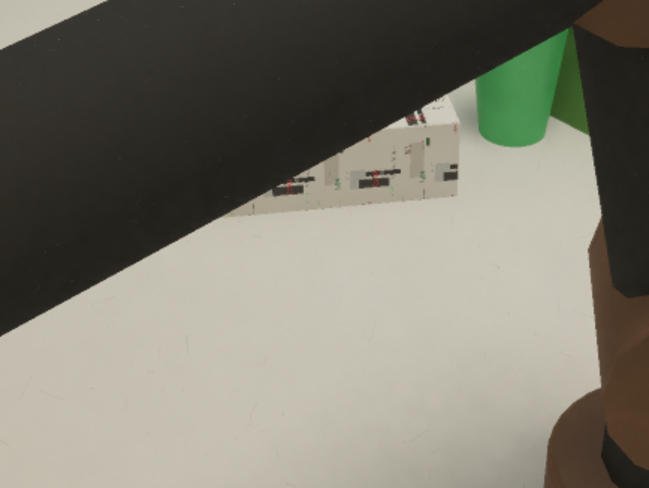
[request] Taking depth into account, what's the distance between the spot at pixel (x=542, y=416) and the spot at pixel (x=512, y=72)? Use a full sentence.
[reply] Measured in 3D, the distance from the spot at pixel (x=542, y=416) to the spot at pixel (x=512, y=72) is 30.1 centimeters.
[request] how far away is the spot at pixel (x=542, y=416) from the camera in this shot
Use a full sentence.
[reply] The camera depth at the spot at pixel (x=542, y=416) is 72.5 centimeters.
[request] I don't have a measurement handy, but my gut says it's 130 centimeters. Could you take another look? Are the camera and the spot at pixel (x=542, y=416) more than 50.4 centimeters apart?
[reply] Yes
